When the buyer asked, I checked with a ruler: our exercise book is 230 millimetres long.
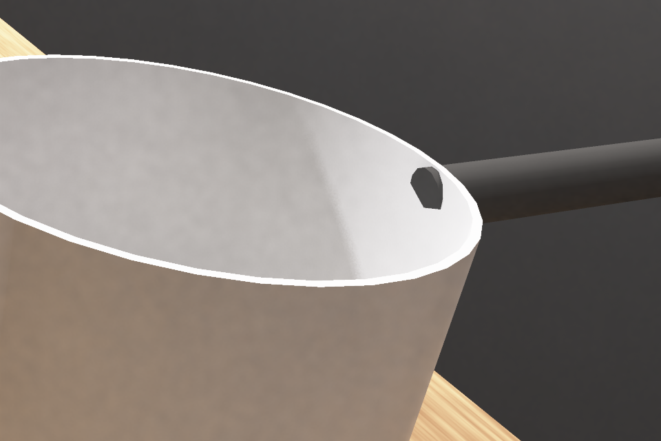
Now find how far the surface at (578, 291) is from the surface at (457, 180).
The distance is about 447 millimetres.
